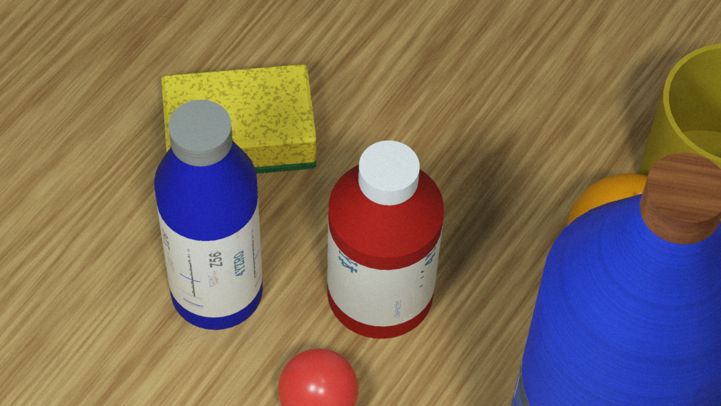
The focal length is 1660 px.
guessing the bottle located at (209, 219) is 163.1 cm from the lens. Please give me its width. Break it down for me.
Depth ≈ 84.3 cm
Edge pixels: (158, 218), (258, 211)
Apparent size = sqrt((258 - 158)^2 + (218 - 211)^2) = 100 px
True size = depth * apparent size / focal length = 84.3 * 100 / 1660 = 5.1 cm
